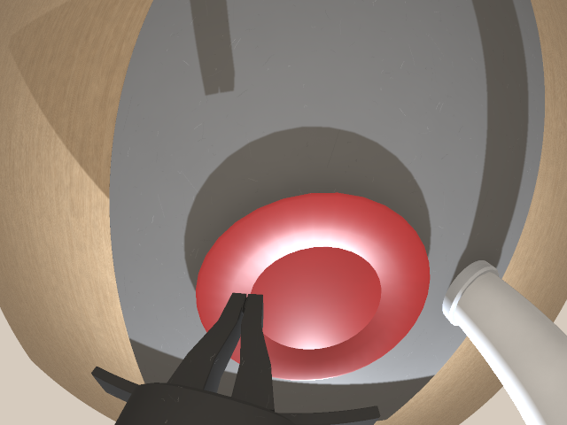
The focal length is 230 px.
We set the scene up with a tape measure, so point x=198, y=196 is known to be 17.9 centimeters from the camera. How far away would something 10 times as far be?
179 centimeters

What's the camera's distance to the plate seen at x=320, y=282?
19.6 centimeters

